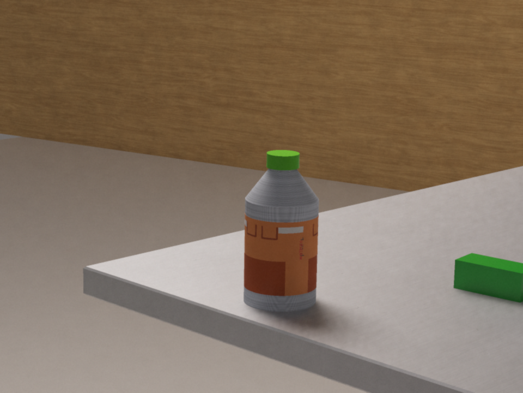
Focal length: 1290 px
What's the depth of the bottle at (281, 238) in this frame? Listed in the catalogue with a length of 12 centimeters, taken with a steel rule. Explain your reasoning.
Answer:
Actual size = 12.0 cm, as given
Opposite edges: (280, 311), (282, 150)
Apparent size = sqrt((282 - 280)^2 + (311 - 150)^2) = 161 px
Distance = focal length * actual size / apparent size = 1290 * 12.0 / 161 = 96.1 cm
